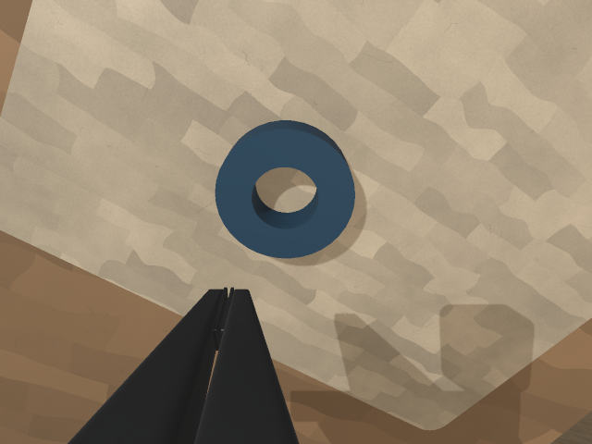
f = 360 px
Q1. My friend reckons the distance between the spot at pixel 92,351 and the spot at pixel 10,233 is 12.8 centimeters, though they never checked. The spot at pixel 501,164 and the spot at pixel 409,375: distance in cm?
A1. 15.5 centimeters

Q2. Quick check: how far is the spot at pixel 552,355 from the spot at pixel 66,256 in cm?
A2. 31.7 centimeters

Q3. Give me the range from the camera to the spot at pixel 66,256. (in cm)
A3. 20.9 centimeters

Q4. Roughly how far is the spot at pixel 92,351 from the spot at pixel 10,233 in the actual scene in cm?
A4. 9.5 centimeters

